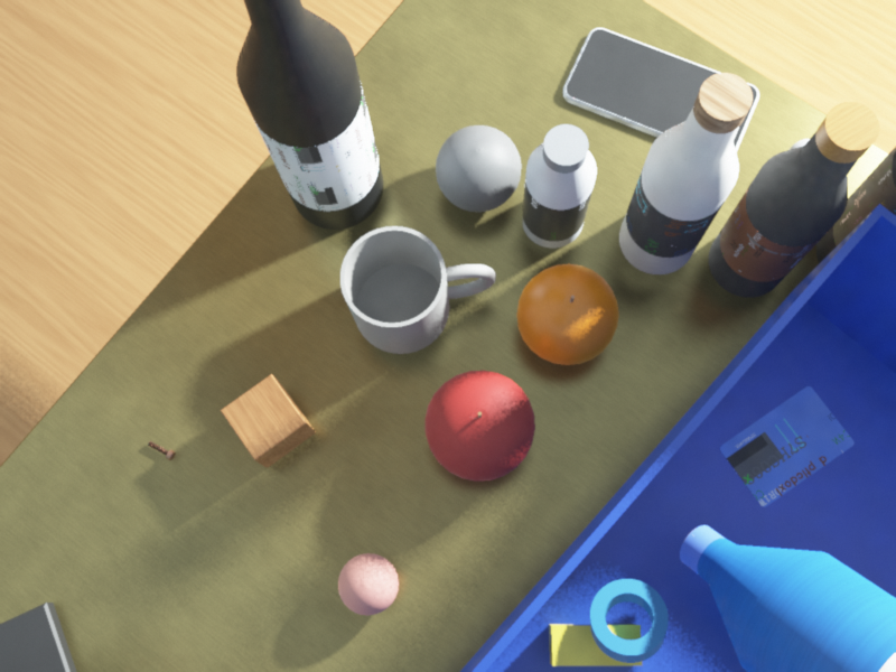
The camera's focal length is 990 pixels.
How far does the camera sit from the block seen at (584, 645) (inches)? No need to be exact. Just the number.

27

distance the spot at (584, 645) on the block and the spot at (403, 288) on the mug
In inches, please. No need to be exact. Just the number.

12

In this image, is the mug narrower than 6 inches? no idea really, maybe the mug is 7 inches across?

yes

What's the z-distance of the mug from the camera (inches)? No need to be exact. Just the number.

31

